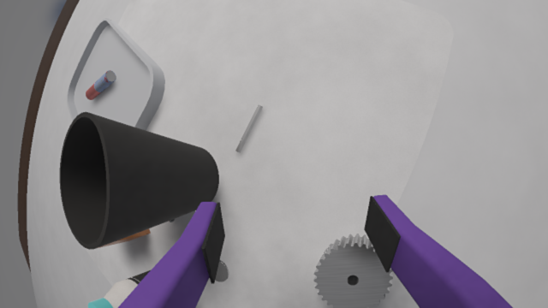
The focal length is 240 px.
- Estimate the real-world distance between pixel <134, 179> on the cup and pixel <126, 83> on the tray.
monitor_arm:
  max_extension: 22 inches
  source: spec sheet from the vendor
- 9 inches
